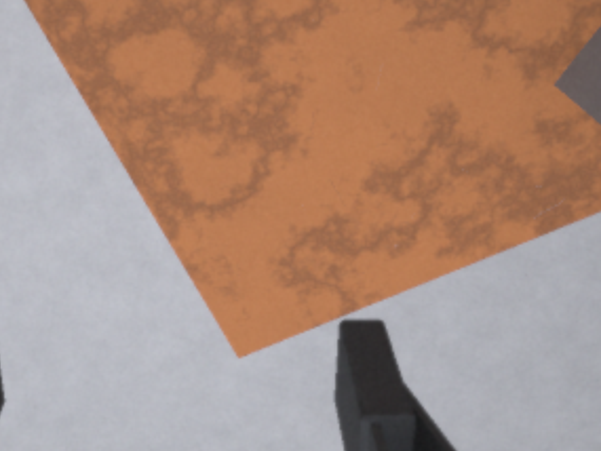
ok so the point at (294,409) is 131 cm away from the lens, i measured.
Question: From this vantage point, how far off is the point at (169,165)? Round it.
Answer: 32 cm

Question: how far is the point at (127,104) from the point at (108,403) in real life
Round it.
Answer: 105 cm

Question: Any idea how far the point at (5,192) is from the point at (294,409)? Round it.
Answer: 56 cm

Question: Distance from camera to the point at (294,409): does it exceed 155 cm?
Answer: nope

